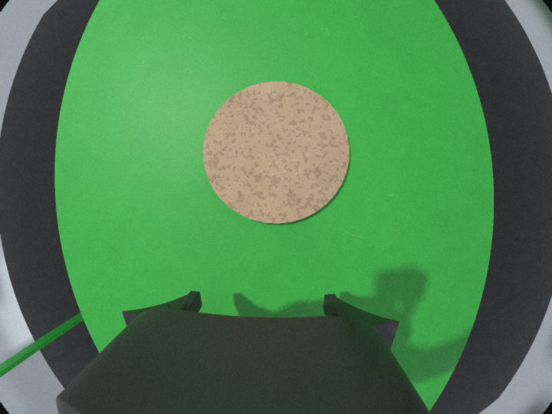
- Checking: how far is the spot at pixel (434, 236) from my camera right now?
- 14.4 centimetres
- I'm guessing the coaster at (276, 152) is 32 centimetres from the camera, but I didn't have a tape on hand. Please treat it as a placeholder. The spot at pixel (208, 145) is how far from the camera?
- 14.1 centimetres
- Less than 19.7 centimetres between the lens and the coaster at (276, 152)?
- yes
